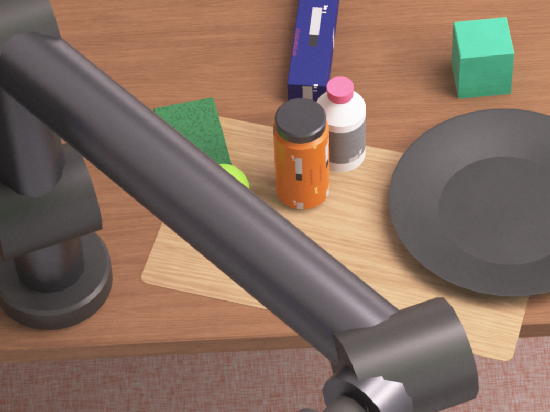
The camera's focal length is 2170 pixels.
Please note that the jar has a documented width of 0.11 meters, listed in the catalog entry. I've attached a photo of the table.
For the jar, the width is 0.11 meters.
